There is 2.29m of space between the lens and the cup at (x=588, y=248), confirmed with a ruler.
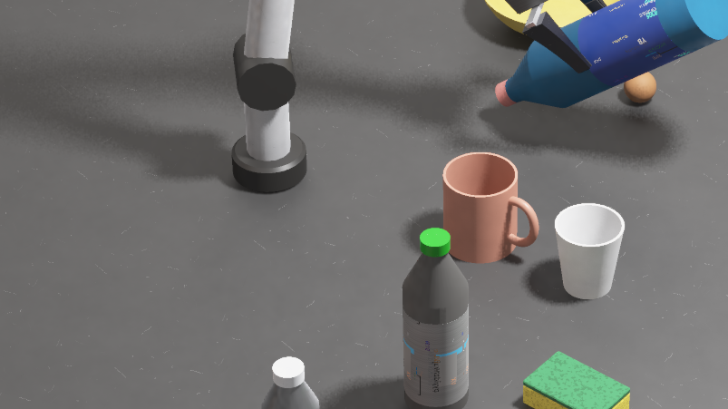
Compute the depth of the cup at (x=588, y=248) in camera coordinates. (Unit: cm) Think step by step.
Depth: about 229.0 cm (as stated)
No estimate is needed, so the answer is 229.0 cm.
